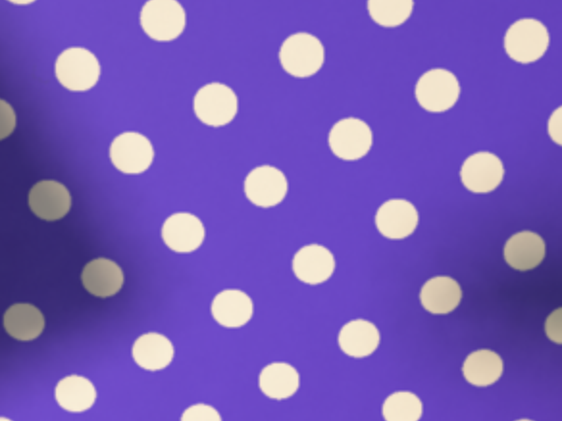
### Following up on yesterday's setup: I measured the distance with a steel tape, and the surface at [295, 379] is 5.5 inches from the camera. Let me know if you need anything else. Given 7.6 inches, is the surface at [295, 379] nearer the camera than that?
yes

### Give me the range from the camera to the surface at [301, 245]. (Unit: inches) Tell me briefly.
The camera is separated from the surface at [301, 245] by 5.3 inches.

